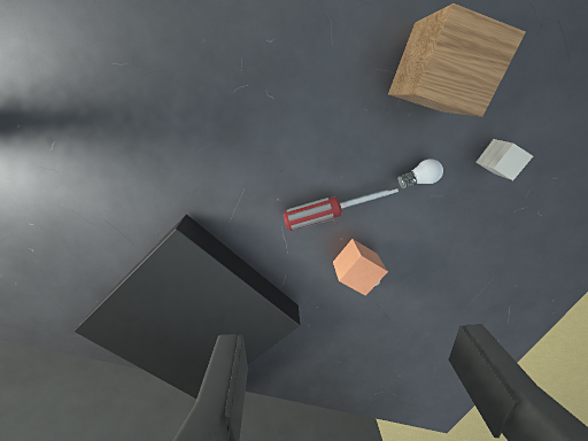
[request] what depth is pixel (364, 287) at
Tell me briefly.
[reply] The camera sees pixel (364, 287) at a depth of 0.31 m.
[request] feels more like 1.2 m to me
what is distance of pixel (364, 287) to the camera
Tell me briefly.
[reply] Pixel (364, 287) sits 0.31 m from the camera.
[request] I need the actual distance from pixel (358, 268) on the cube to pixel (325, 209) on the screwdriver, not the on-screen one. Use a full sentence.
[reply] As the crow flies, pixel (358, 268) on the cube to pixel (325, 209) on the screwdriver is 0.07 m.
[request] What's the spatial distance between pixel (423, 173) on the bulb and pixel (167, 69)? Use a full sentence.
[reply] Measured in 3D, the distance from pixel (423, 173) on the bulb to pixel (167, 69) is 0.25 m.
